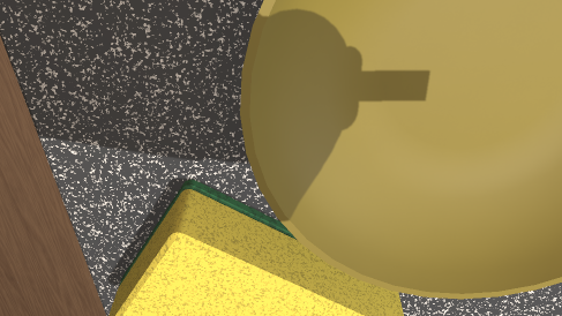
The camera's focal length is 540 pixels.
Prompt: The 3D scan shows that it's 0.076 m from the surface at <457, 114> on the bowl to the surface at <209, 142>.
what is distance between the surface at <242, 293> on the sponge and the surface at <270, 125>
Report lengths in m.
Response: 0.056 m

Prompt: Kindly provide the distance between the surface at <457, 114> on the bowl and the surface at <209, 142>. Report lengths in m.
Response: 0.076 m

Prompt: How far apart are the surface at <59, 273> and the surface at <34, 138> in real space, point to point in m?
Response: 0.298 m

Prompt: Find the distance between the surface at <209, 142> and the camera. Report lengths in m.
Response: 0.169 m

